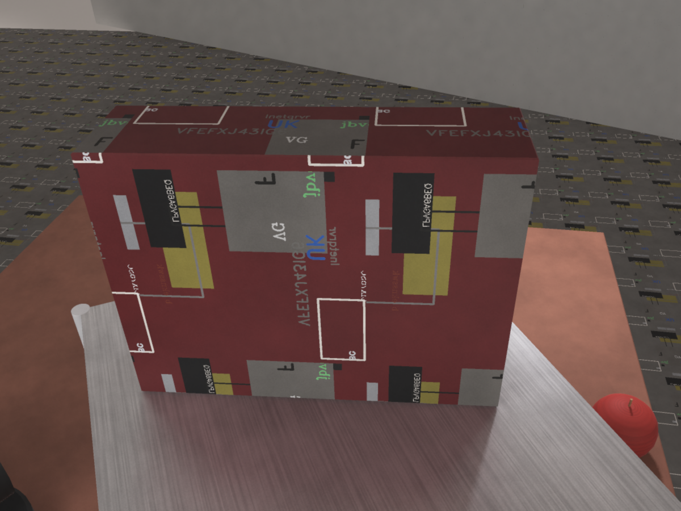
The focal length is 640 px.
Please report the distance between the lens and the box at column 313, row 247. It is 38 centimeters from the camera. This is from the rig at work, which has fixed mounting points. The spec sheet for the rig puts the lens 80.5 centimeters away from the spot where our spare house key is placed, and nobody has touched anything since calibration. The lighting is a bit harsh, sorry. 38 centimeters.
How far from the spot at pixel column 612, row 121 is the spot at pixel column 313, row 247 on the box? Straight line: 359.2 centimeters.
